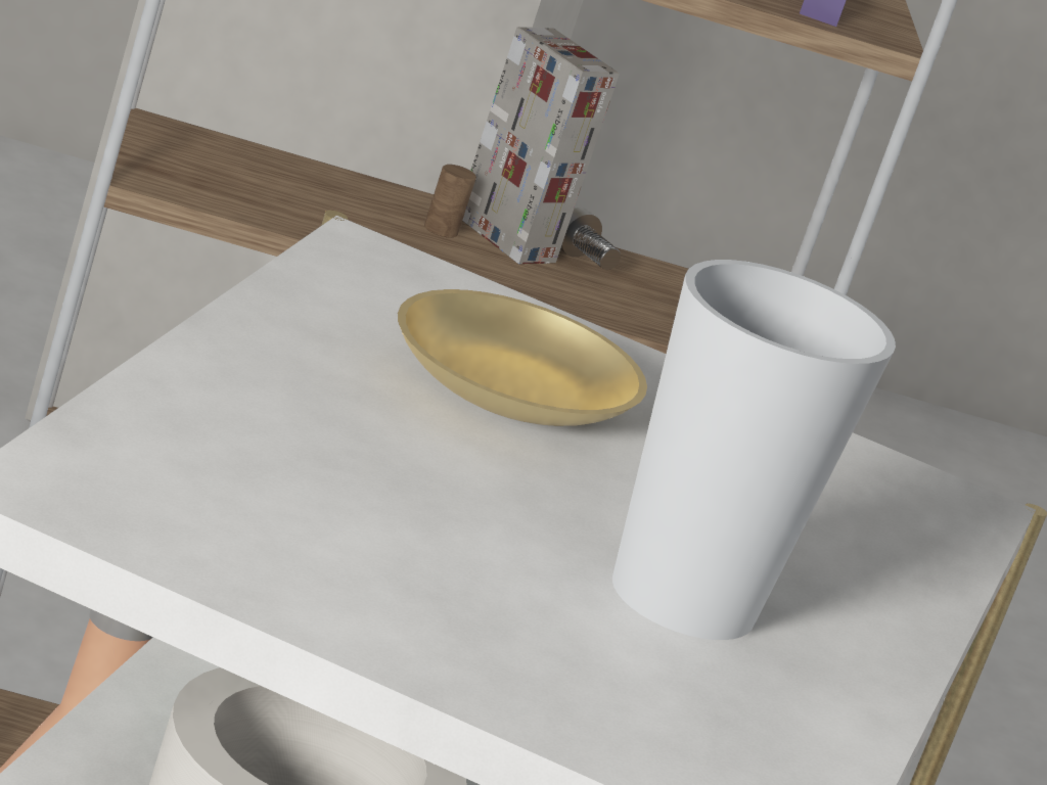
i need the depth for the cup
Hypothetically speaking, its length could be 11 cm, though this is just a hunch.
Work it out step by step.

Actual size ~ 11.9 cm
Edges: (637, 612), (807, 278)
Size in the image = sqrt((807 - 637)**2 + (612 - 278)**2) = 375 px
Focal length ~ 3310 px
Distance from the camera = focal length * actual size / size in the image = 3310 * 11.9 / 375 = 105.0 cm
